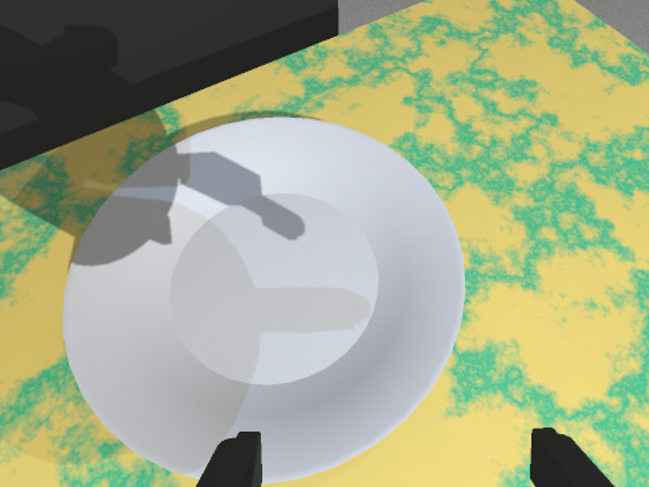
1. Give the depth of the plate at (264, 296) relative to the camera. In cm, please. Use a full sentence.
The camera sees the plate at (264, 296) at a depth of 24.1 centimeters.
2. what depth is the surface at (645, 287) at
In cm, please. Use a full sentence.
Relative to the camera, the surface at (645, 287) sits at a depth of 23.5 centimeters.
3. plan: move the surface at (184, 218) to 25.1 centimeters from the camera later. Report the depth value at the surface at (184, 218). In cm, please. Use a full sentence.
The distance between the lens and the surface at (184, 218) is 26.3 centimeters.
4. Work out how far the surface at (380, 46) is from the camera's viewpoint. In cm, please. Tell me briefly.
The surface at (380, 46) sits 34 centimeters from the camera.
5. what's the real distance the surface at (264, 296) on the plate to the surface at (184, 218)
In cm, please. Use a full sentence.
In the real scene, the surface at (264, 296) on the plate and the surface at (184, 218) are separated by 6.9 centimeters, point to point.
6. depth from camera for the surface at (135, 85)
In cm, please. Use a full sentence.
The z-distance from the camera to the surface at (135, 85) is 68.3 centimeters.
